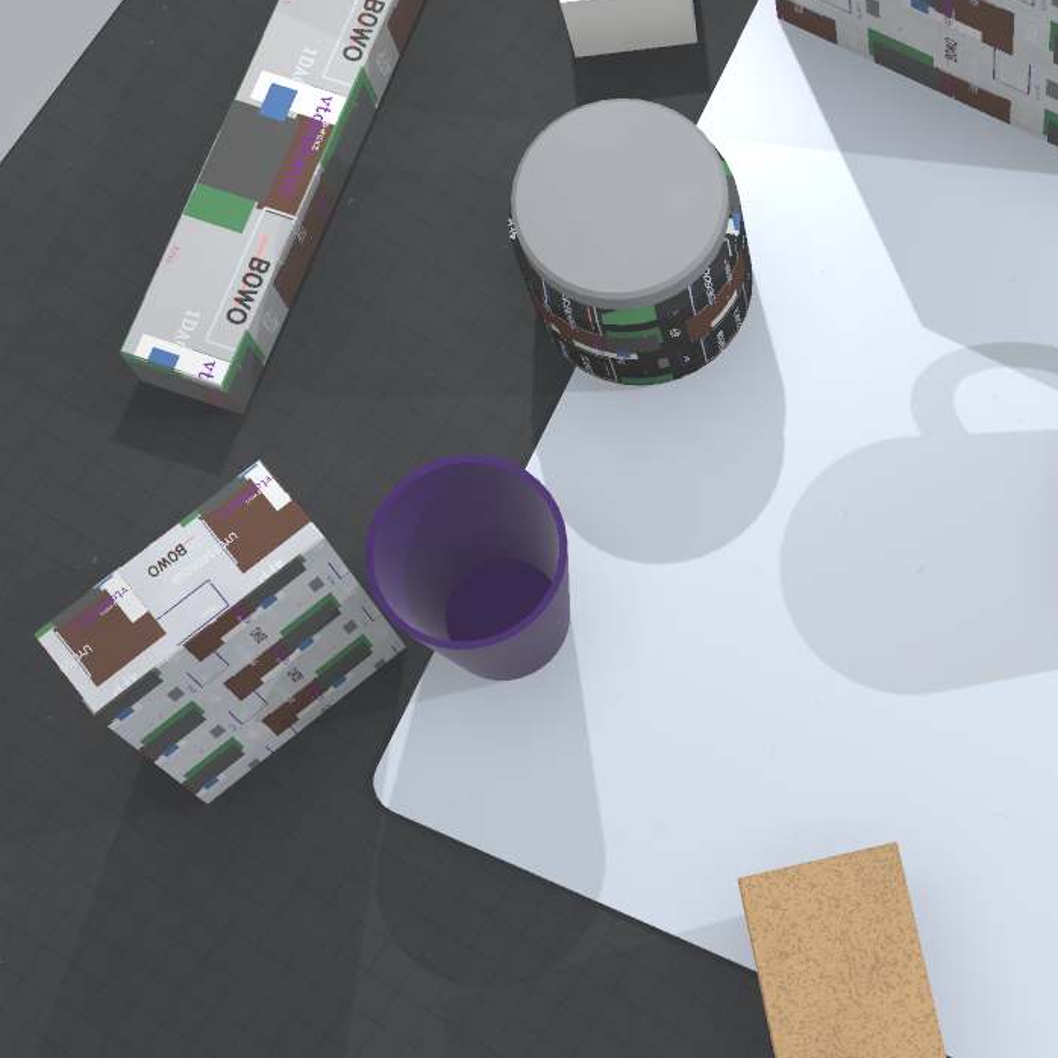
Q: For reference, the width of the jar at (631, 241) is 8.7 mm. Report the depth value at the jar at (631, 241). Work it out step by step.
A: 8.7 mm can't be right, so I'll go by the picture.
Physical size: about 8.7 cm
Edge pixels: (521, 269), (741, 214)
Apparent size = sqrt((741 - 521)^2 + (269 - 214)^2) = 227 px
Focal length: about 2960 px
Distance = focal length * physical size / apparent size = 2960 * 8.7 / 227 = 113.4 cm
